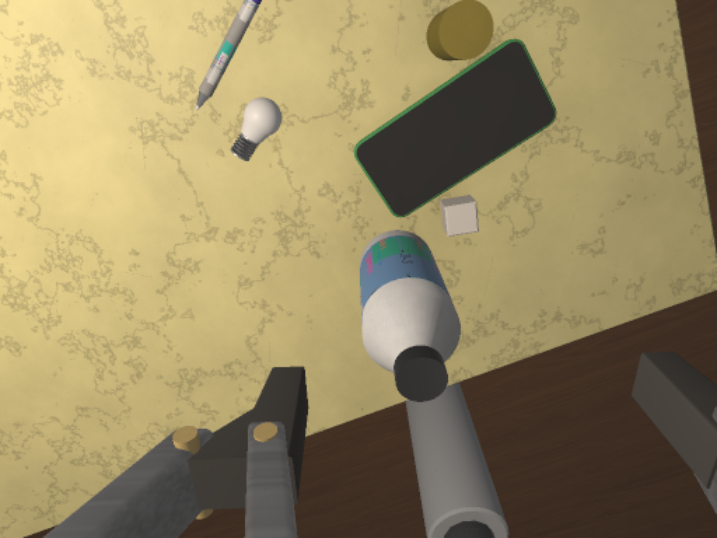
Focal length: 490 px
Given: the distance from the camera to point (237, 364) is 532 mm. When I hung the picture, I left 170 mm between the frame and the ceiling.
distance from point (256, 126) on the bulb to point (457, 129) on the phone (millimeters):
172
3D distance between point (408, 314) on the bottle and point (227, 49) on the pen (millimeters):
261
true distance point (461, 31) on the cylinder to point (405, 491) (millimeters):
1485
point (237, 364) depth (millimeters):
532
